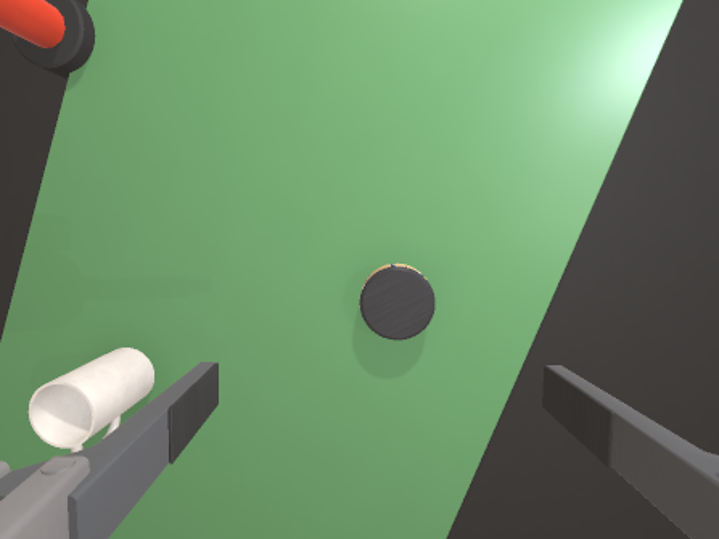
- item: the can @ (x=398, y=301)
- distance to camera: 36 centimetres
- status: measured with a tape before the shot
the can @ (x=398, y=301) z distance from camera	36 centimetres
